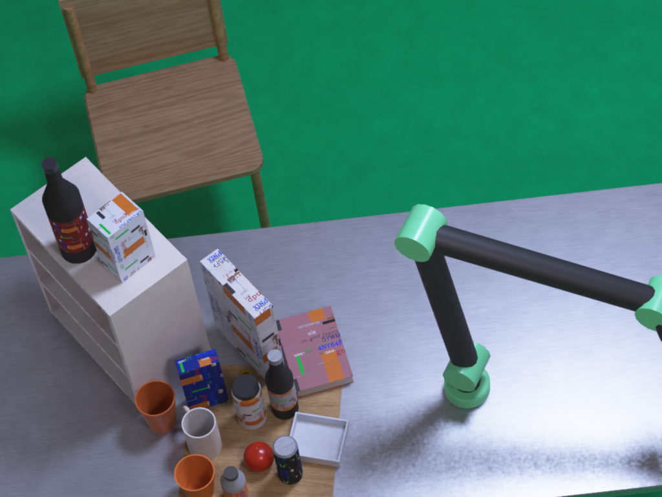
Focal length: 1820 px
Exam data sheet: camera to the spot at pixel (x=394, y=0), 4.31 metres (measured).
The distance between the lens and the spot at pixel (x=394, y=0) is 4.31 metres.
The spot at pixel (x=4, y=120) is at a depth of 4.2 metres.
